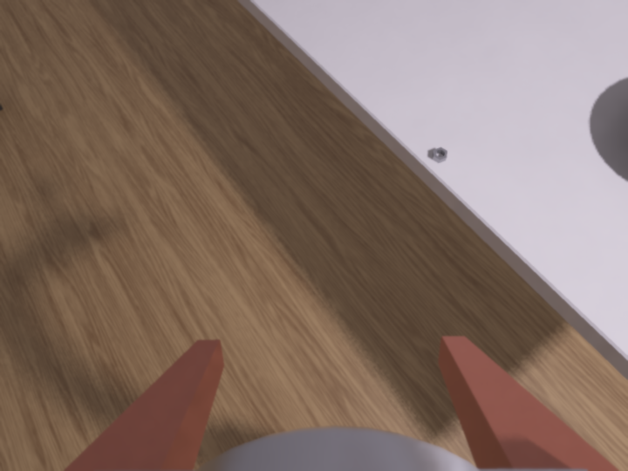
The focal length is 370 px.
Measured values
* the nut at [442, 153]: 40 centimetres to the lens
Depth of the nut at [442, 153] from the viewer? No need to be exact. 40 centimetres
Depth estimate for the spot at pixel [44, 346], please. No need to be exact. 132 centimetres
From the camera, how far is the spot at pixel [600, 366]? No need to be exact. 109 centimetres
